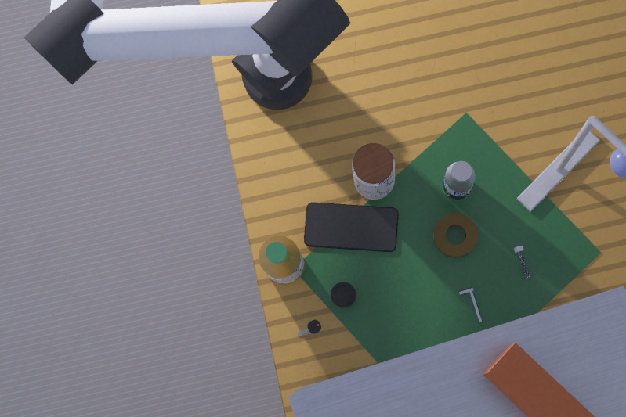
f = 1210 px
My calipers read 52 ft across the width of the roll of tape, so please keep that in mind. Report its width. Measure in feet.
52 ft can't be right. It looks like about 0.2 ft.

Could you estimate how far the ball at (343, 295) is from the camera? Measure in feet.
6 ft.

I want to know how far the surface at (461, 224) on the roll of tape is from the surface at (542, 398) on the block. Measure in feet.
2.2 ft.

